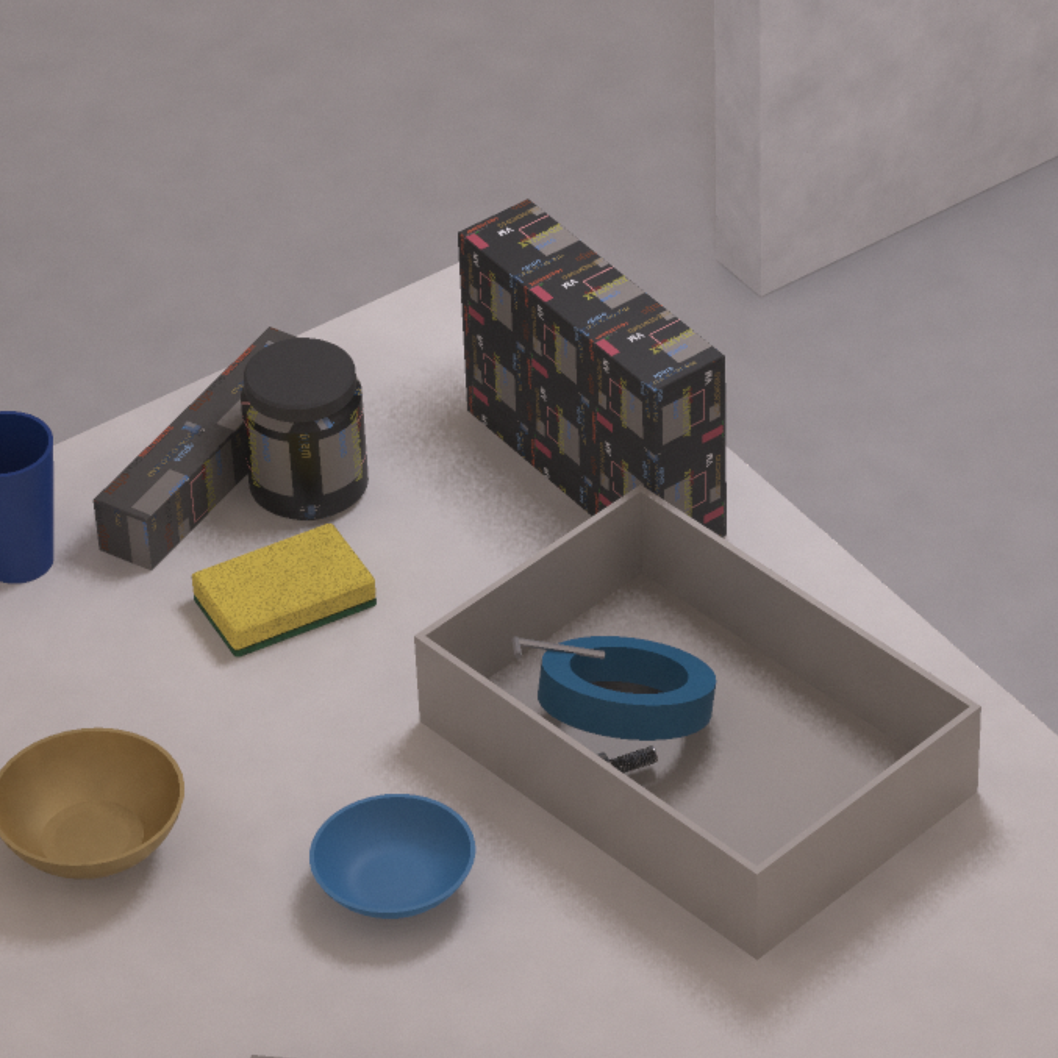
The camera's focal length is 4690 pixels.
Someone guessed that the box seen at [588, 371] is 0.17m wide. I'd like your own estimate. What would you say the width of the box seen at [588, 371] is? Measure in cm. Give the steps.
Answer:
Depth ≈ 312.3 cm
Opposite edges: (460, 277), (726, 490)
Span in the image = √((726 − 460)² + (490 − 277)²) = 341 px
Actual span = depth × span in the image ÷ focal length = 312.3 × 341 ÷ 4690 = 22.7 cm
